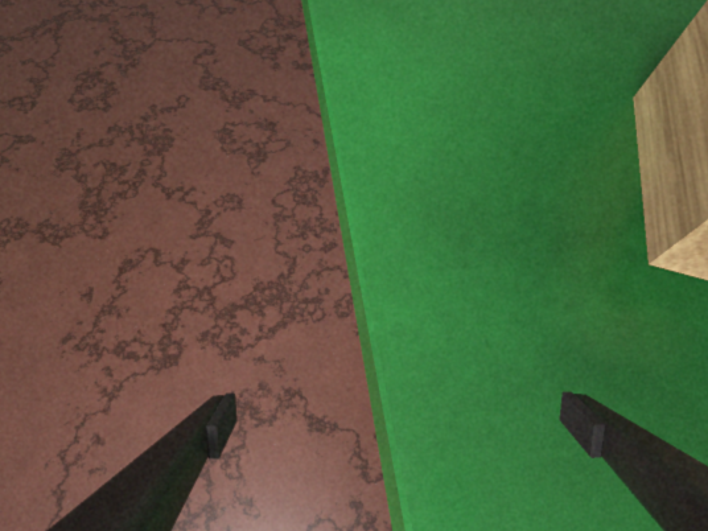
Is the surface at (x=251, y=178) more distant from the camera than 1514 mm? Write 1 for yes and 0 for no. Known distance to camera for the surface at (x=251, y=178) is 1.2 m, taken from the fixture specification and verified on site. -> 0
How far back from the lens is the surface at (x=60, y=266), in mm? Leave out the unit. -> 1019
